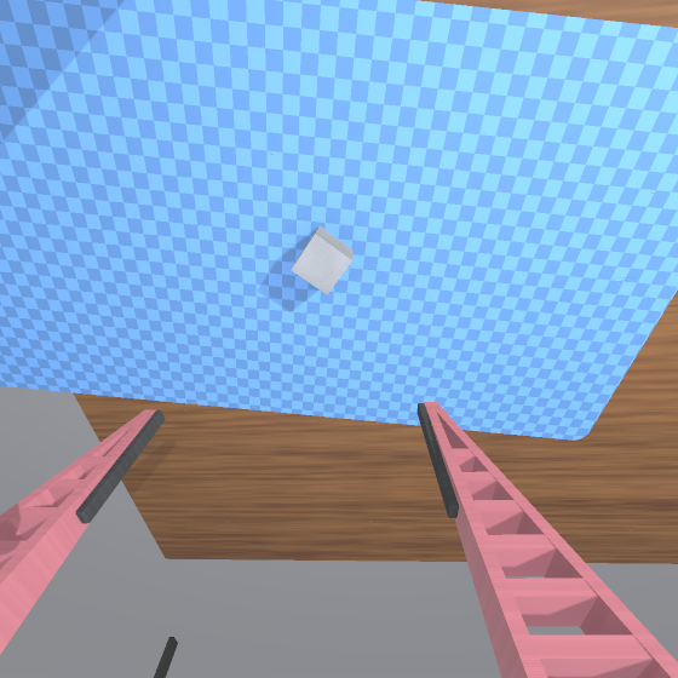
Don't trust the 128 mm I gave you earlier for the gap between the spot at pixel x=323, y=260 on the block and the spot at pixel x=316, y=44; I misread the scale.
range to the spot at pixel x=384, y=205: 217 mm
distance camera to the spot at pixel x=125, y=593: 1845 mm
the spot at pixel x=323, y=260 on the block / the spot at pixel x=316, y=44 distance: 116 mm
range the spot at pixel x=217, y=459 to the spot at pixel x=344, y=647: 2521 mm
